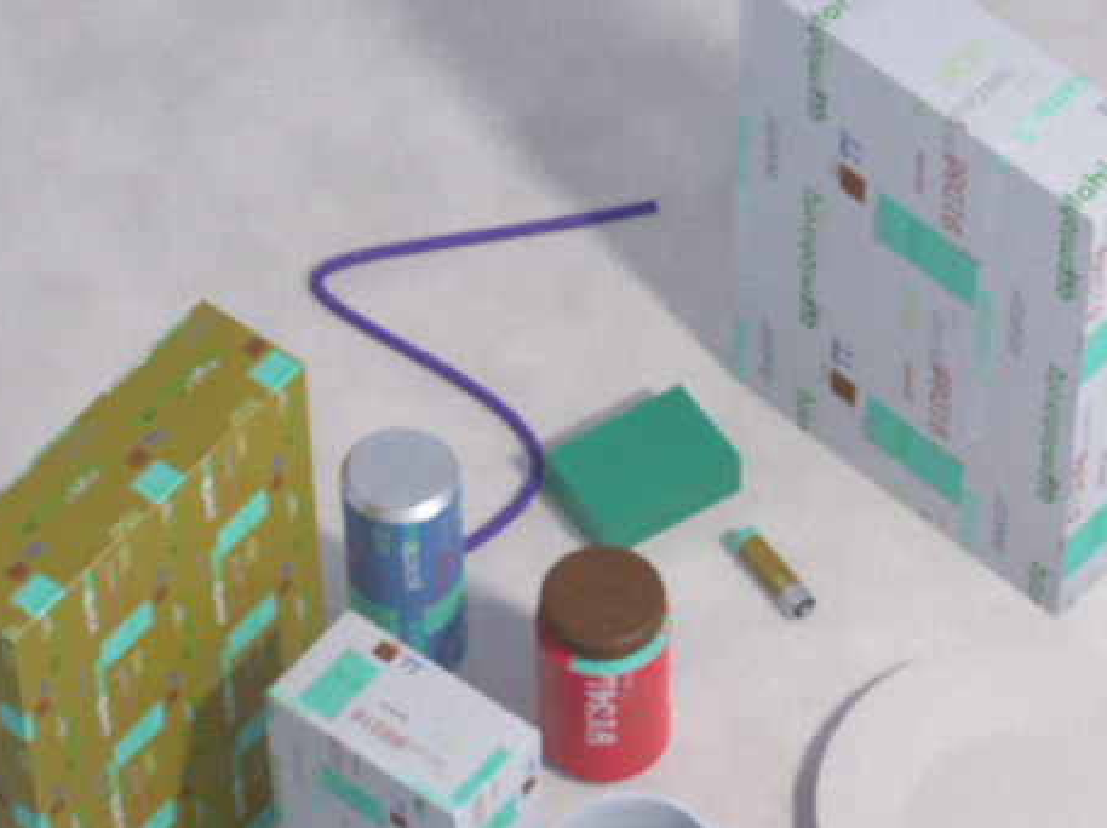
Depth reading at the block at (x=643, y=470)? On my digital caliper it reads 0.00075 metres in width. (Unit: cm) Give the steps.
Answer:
0.00075 metres can't be right, so I'll go by the picture.
Physical size ≈ 5.9 cm
Endpoints: (613, 417), (671, 526)
Size in the image = √((671 − 613)² + (526 − 417)²) = 123 px
Focal length ≈ 6020 px
Depth = focal length × physical size / size in the image = 6020 × 5.9 / 123 = 288.8 cm
